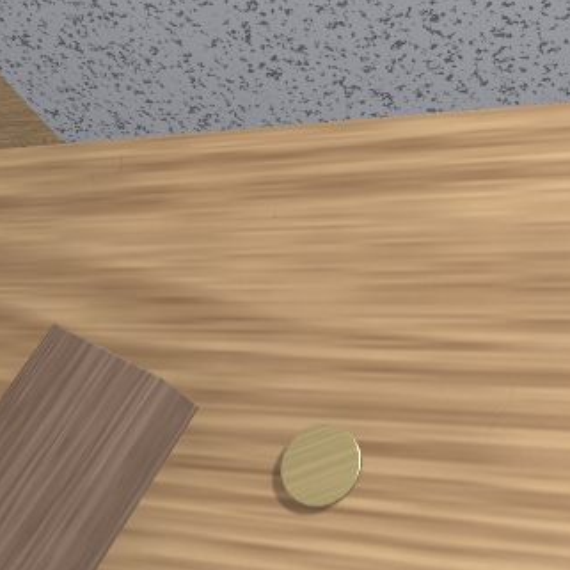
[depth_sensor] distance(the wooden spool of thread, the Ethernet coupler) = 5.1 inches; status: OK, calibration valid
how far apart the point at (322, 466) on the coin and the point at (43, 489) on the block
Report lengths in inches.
3.1 inches.

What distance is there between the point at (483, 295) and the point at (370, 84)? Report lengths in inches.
21.5 inches.

